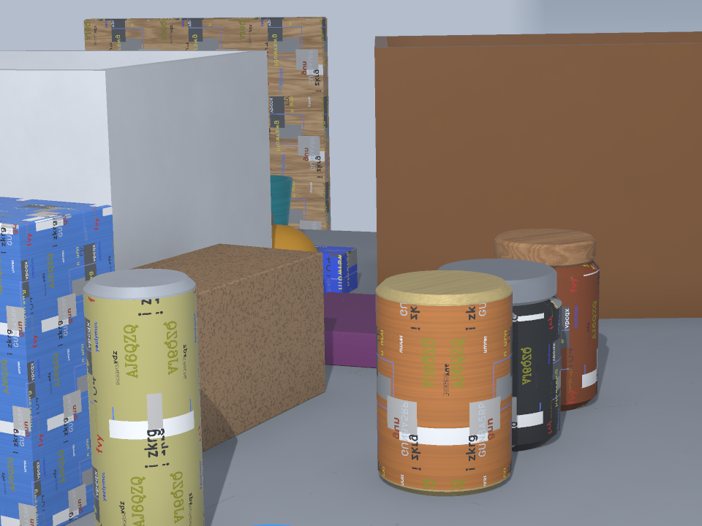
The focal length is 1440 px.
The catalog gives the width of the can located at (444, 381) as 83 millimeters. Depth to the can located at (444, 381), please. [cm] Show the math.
Real size ≈ 8.3 cm (given)
Opposite edges: (376, 383), (511, 383)
Size in the image = 511 - 376 = 135 px
Depth = focal length × real size / size in the image = 1440 × 8.3 / 135 = 88.5 cm
